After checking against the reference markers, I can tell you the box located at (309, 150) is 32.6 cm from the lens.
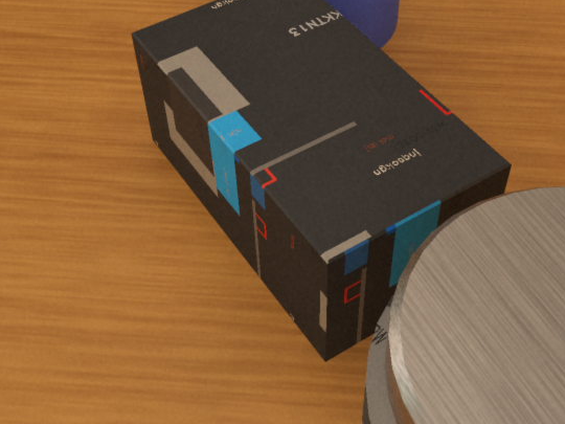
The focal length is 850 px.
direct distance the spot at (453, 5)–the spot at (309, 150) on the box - 21.3 cm
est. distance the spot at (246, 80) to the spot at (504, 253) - 18.2 cm
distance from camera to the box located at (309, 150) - 32.6 cm
